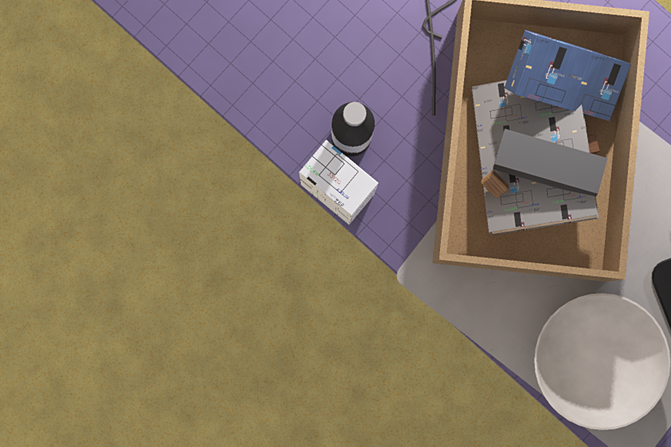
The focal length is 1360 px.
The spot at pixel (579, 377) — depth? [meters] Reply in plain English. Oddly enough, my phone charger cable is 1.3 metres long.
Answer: 2.01 metres, roughly.
